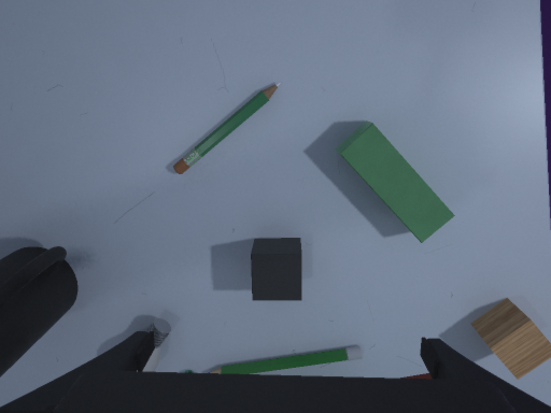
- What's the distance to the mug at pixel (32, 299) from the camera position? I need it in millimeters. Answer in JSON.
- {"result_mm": 303}
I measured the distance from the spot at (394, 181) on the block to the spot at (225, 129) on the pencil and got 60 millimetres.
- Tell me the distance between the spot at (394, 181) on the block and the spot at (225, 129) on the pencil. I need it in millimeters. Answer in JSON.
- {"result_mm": 60}
